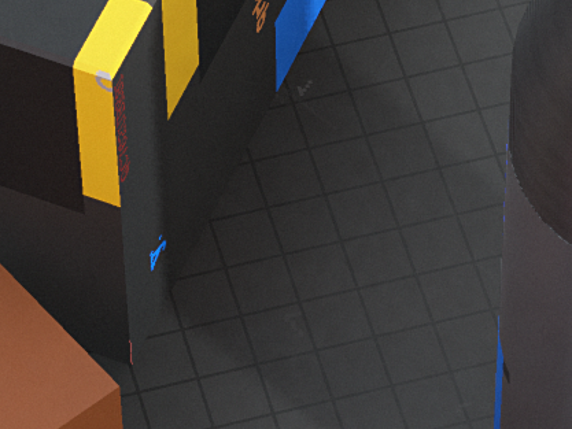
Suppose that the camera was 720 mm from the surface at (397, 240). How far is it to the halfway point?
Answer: That comes to 360 mm.
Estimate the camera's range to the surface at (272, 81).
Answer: The surface at (272, 81) is at a depth of 732 mm.
